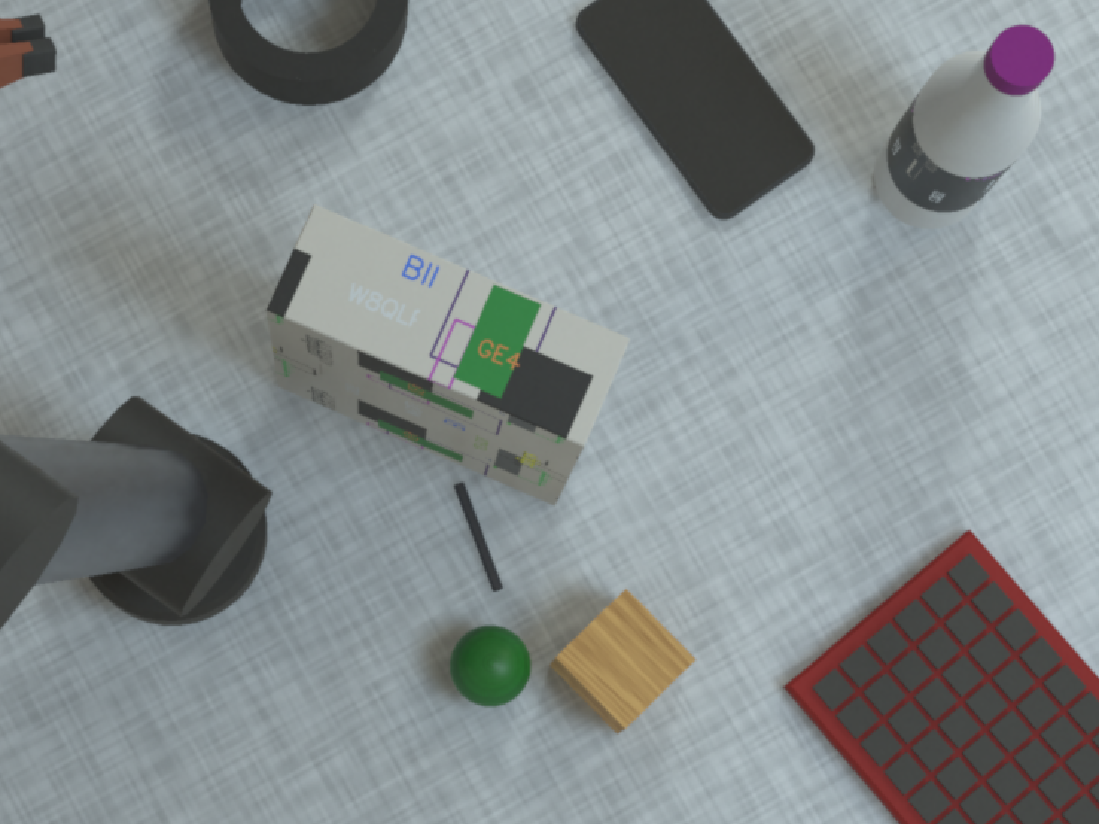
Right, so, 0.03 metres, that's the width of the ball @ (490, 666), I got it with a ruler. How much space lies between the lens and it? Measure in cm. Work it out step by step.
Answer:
Physical span = 3.0 cm (as stated)
Endpoints: (450, 666), (530, 666)
Span in the image = 530 - 450 = 80 px
Focal length ≈ 2920 px
Distance from the camera = focal length * physical span / span in the image = 2920 * 3.0 / 80 = 109.5 cm
